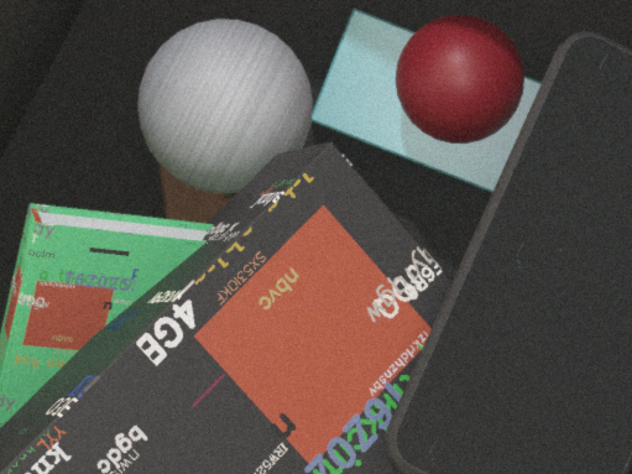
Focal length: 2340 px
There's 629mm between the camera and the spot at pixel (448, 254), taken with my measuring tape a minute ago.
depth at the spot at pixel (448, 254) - 629mm
